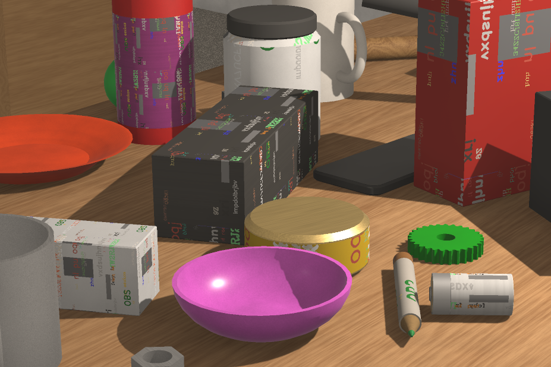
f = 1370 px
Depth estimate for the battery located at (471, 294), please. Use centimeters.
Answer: 83.9 centimetres.
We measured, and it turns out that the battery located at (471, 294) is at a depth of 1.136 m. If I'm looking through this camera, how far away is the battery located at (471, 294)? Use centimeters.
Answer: It's 113.6 centimetres, as stated.
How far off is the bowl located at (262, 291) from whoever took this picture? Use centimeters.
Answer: The depth is 118.4 centimetres.
